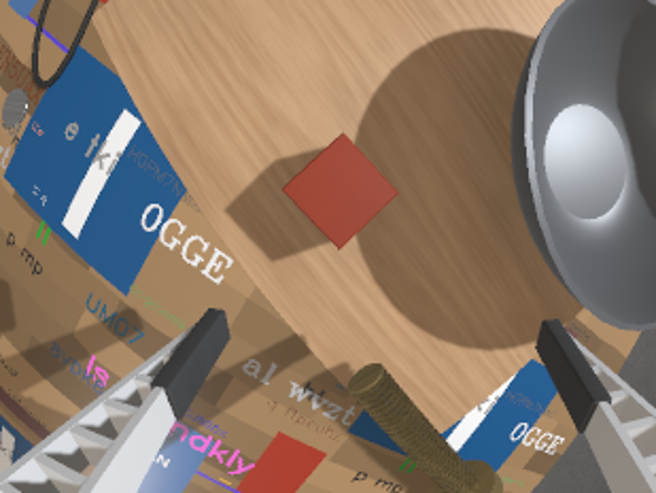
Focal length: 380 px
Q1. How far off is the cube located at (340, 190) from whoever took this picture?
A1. 14 cm

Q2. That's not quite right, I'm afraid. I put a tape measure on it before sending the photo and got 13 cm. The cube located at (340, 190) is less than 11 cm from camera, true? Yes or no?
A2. No

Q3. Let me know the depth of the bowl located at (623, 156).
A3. 16 cm

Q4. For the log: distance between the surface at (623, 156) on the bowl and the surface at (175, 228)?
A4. 24 cm

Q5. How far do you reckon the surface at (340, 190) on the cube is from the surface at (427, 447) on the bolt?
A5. 12 cm

